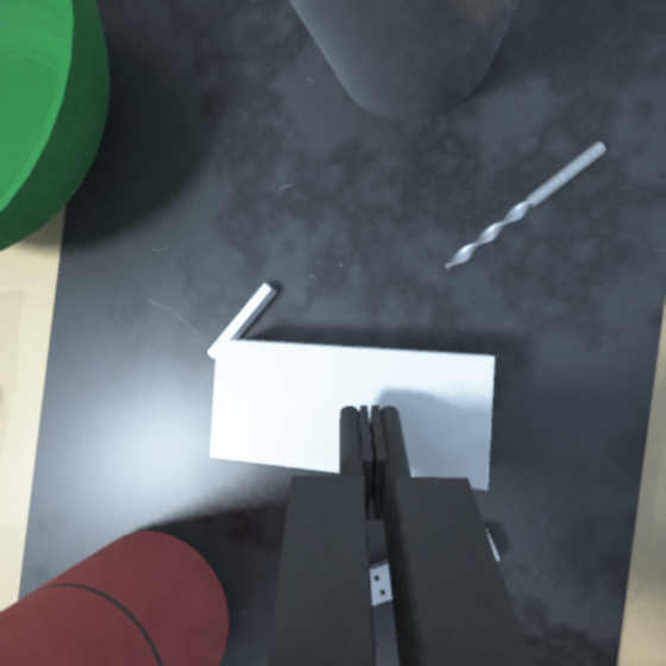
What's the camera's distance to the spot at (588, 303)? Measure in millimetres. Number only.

160

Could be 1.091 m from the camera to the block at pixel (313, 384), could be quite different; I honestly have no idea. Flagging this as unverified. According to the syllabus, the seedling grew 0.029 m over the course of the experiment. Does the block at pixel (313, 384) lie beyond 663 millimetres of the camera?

no

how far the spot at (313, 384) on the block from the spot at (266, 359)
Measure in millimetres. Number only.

18

